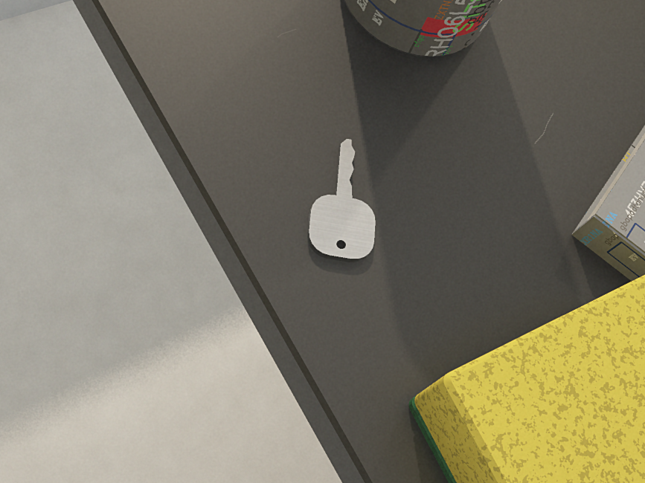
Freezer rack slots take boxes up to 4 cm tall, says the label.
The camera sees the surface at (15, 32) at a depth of 105 cm.
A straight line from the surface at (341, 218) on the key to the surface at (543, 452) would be 12 cm long.
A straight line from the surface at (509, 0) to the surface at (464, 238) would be 14 cm long.
